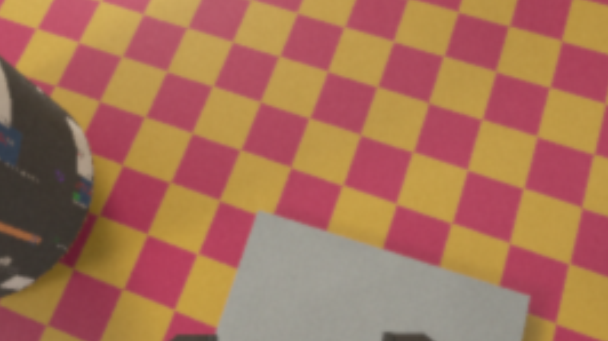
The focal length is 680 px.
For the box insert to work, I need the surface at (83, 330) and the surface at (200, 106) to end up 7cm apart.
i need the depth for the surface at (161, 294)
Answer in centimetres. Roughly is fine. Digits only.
23
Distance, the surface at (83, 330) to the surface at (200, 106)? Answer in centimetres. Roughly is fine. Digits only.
8
